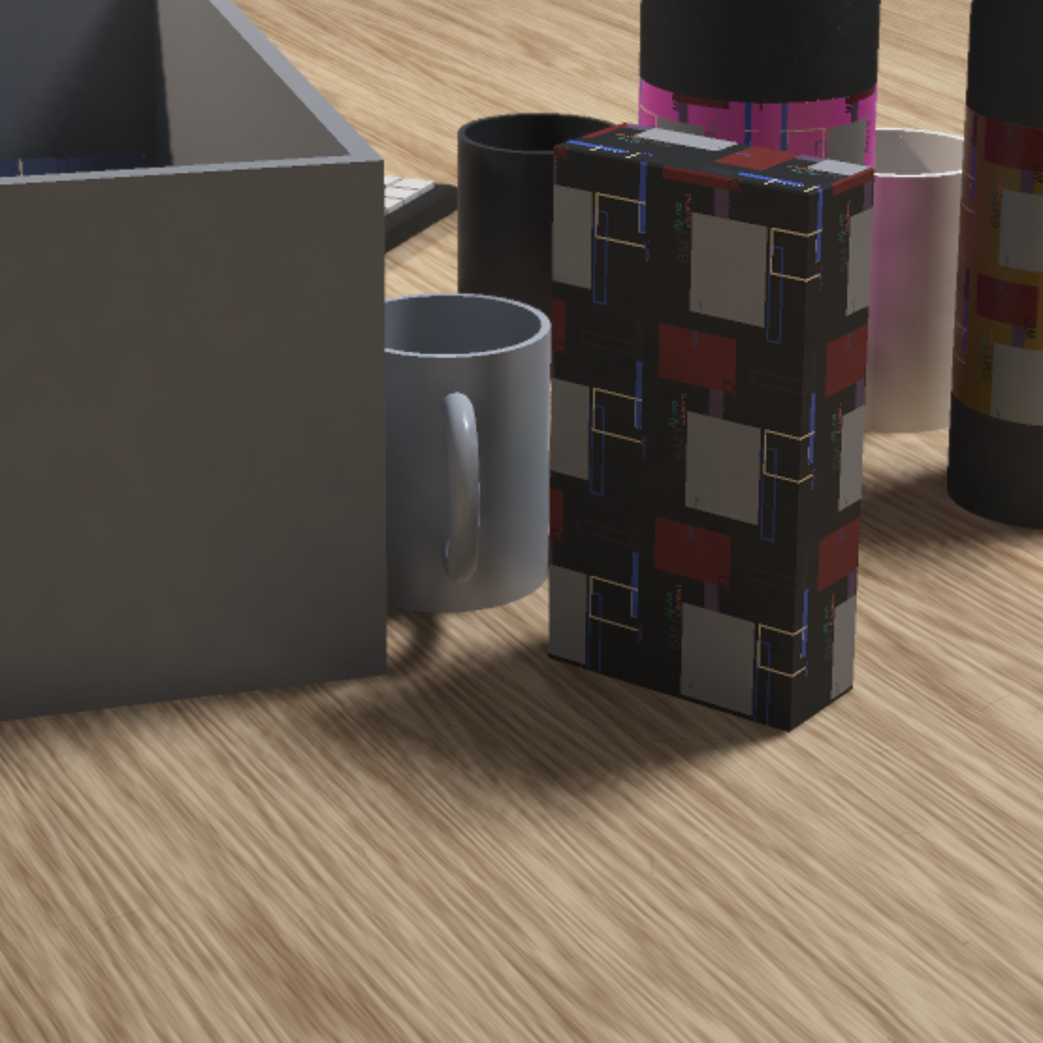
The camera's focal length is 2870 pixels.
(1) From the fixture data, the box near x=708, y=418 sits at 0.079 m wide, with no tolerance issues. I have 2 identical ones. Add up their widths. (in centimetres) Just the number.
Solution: 15.8
